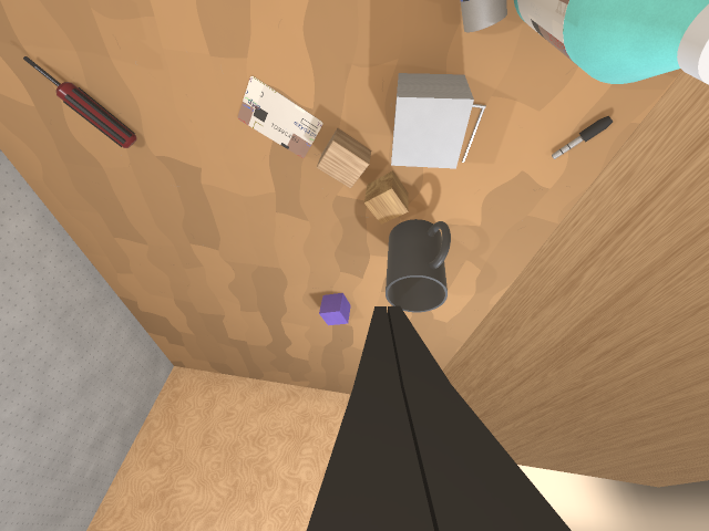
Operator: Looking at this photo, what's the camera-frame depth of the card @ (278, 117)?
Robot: roughly 0.348 meters
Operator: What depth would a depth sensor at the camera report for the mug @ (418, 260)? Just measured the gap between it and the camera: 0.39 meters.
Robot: 0.39 meters
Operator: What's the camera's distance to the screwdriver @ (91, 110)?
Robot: roughly 0.359 meters
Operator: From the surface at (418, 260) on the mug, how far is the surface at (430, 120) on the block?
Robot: roughly 0.169 meters
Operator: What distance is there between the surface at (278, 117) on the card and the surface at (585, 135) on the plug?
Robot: roughly 0.336 meters
